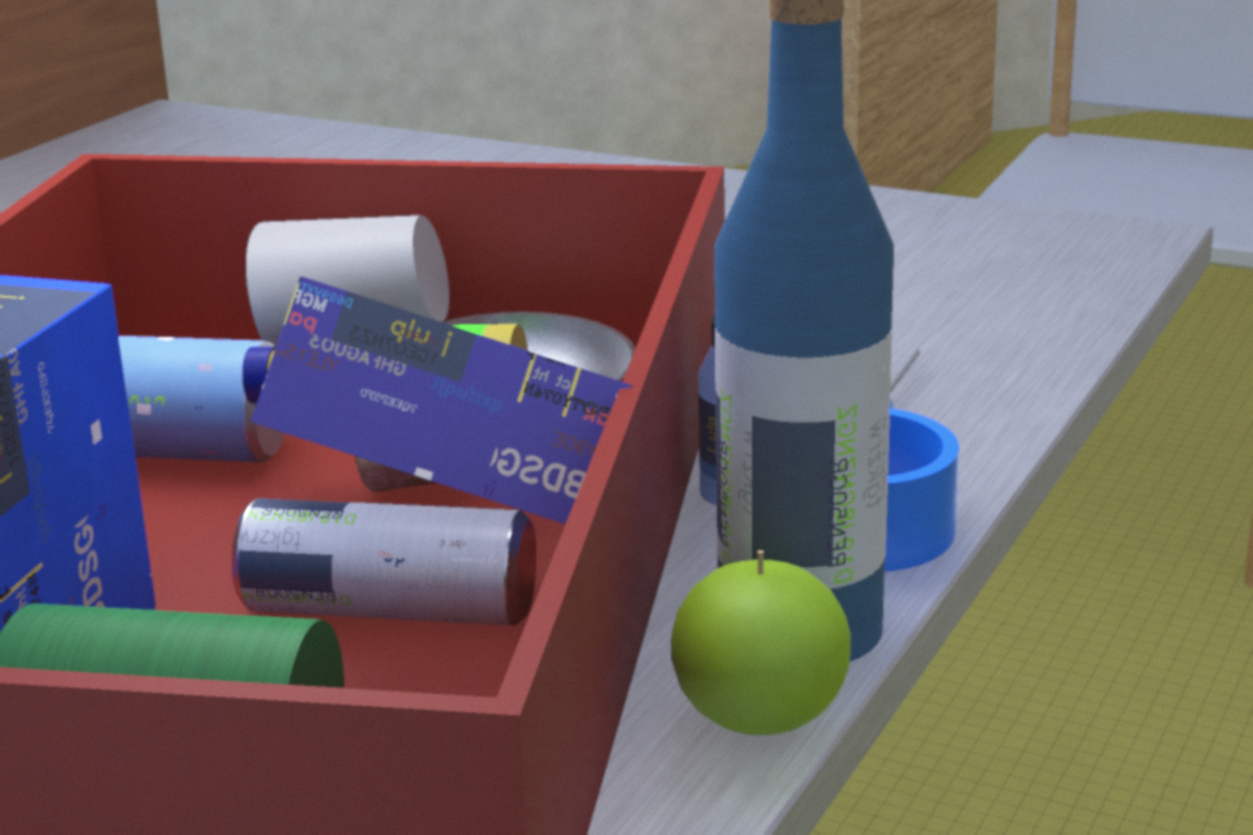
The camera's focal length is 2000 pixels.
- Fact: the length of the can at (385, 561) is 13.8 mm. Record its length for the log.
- It looks closer to 13.8 centimetres, so I'd double-check that 13.8 mm.
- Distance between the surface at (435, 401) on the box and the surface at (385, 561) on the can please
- 8.2 centimetres
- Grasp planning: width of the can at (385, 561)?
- 5.1 centimetres
